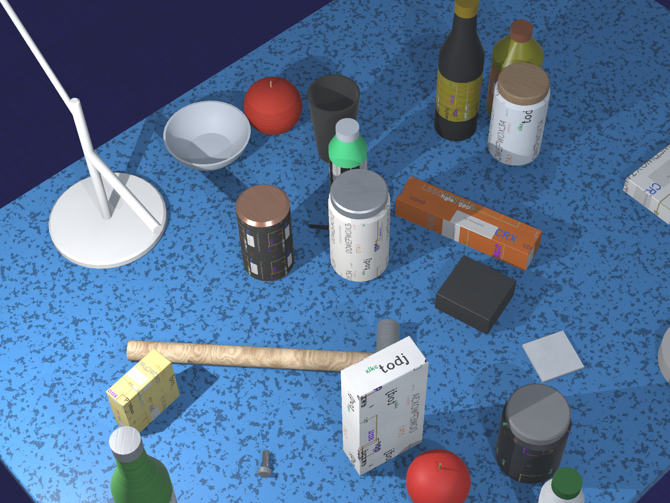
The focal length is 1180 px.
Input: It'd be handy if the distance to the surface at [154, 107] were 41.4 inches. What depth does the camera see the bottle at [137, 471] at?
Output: 45 inches
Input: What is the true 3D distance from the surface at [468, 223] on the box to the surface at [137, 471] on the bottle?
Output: 22.5 inches
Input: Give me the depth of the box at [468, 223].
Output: 59.4 inches
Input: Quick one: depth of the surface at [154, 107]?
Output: 110.9 inches
